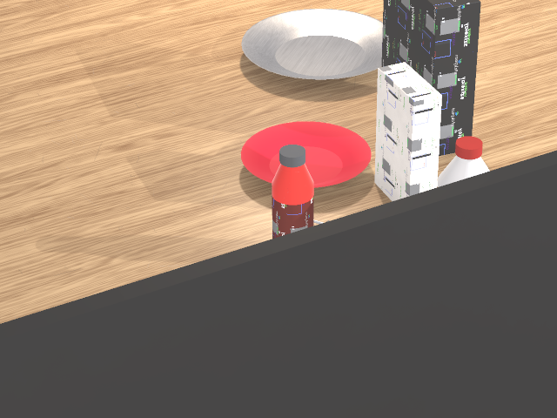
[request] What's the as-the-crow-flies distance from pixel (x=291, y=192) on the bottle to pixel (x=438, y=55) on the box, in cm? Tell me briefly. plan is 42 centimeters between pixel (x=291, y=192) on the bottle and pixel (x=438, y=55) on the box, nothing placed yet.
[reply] 31 centimeters
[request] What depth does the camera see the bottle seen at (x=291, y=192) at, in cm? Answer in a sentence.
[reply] It's about 170 centimeters away.
